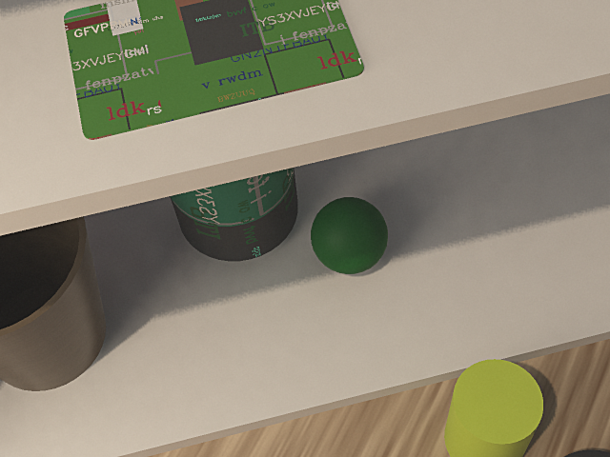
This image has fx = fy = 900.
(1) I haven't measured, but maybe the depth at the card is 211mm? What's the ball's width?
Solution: ~38mm
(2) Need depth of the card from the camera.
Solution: ~278mm
